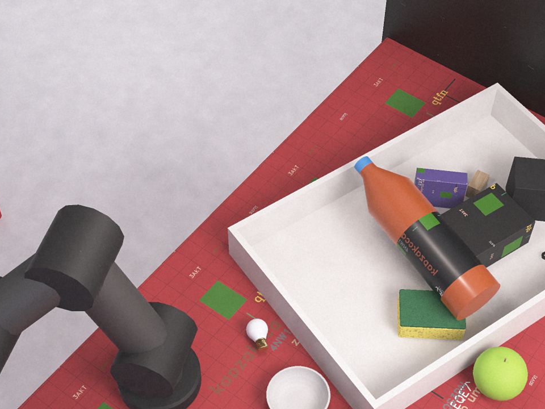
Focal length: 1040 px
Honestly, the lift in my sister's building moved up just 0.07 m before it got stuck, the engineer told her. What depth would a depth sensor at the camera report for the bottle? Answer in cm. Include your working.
Physical size ≈ 31.8 cm
Opposite edges: (357, 160), (482, 306)
Size in pixels = √((482 − 357)² + (306 − 160)²) = 192 px
Depth = focal length × physical size / size in pixels = 1040 × 31.8 / 192 = 172.2 cm
